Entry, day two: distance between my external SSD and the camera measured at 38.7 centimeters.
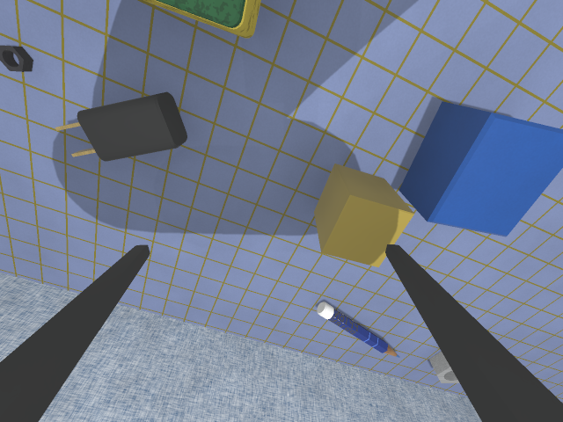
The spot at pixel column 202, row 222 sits 15.5 centimeters from the camera.
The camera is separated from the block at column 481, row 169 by 9.8 centimeters.
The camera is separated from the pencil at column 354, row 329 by 19 centimeters.
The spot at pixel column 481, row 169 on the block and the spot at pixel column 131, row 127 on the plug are 14.5 centimeters apart.
